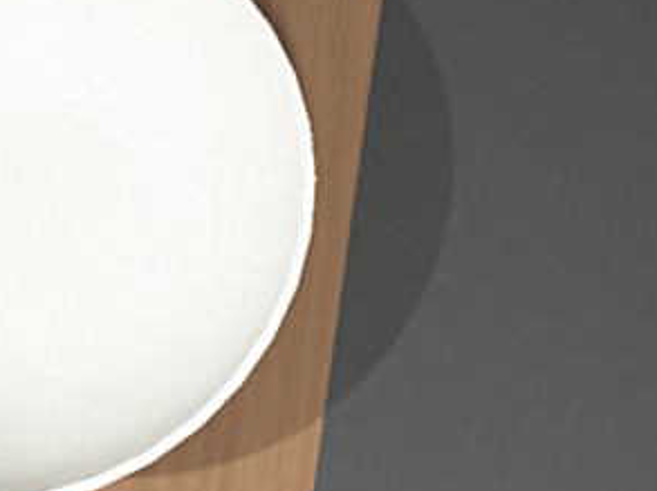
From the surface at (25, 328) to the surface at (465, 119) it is 0.159 m.
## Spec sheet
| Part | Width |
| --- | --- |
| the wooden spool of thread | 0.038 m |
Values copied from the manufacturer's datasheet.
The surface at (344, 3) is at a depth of 0.625 m.
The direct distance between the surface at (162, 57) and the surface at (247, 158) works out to 0.047 m.
